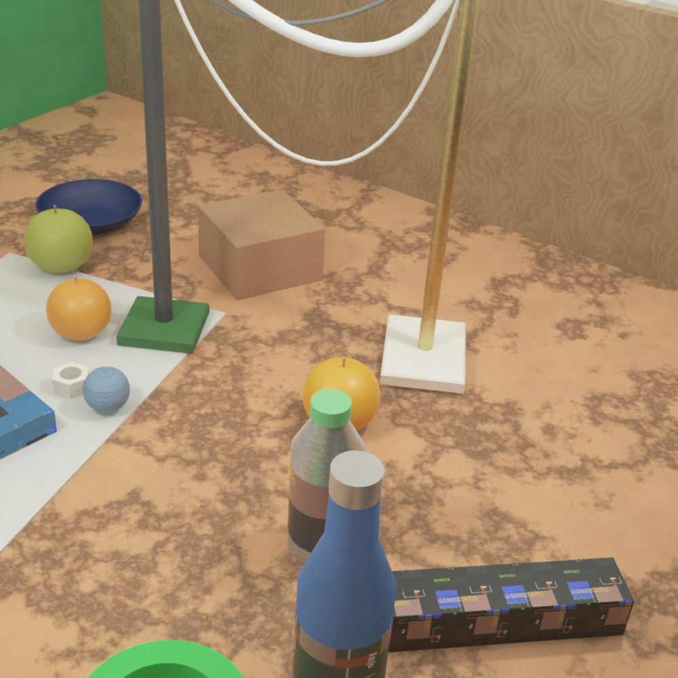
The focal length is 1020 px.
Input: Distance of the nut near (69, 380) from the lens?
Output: 37.9 inches
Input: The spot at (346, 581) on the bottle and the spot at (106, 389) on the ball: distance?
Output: 16.2 inches
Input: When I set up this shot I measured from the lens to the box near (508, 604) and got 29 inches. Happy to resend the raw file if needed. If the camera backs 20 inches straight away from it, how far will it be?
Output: 49 inches
